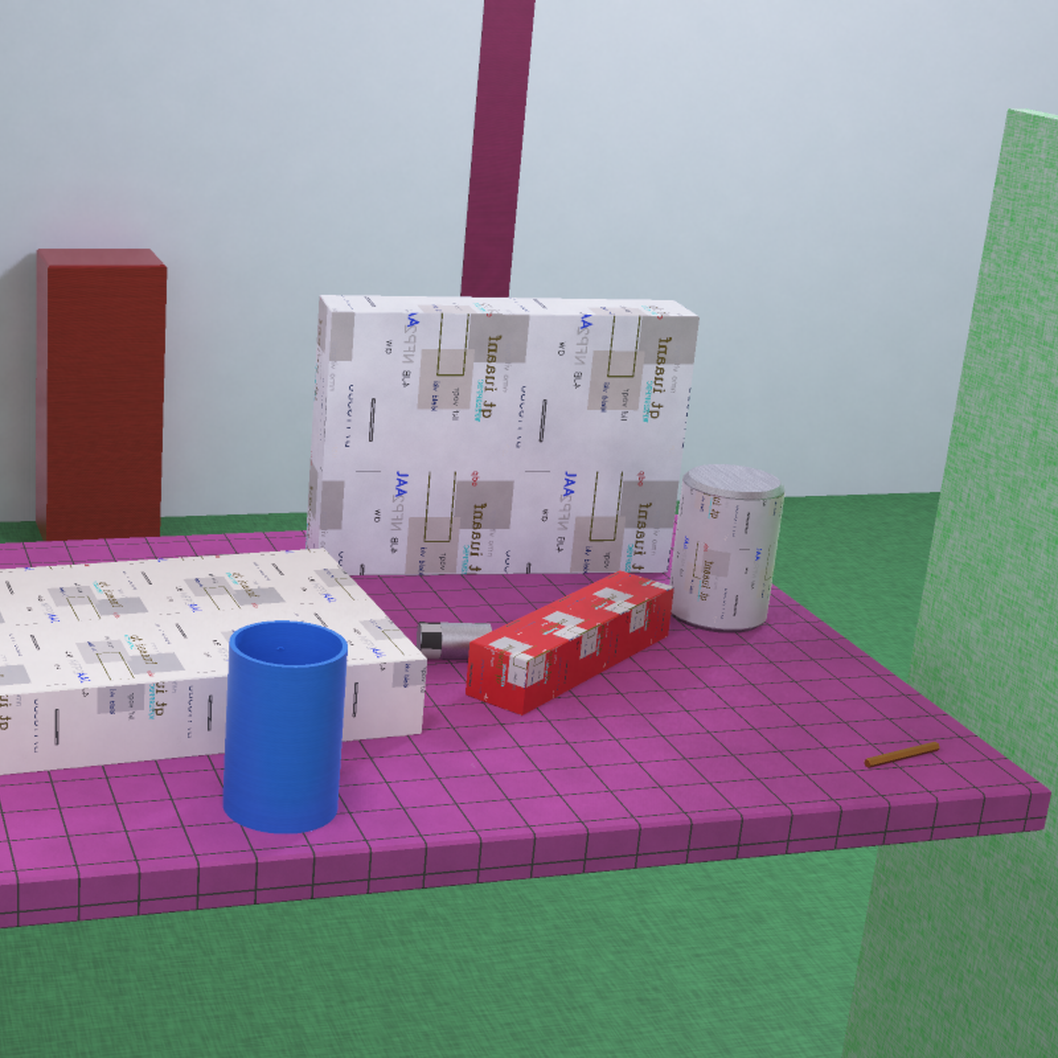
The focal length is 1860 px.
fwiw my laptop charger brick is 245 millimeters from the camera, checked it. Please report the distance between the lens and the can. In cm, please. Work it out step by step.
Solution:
Real size ≈ 7.3 cm
Edges: (675, 541), (775, 555)
Apparent size = √((775 − 675)² + (555 − 541)²) = 101 px
Depth = focal length × real size / apparent size = 1860 × 7.3 / 101 = 134.4 cm
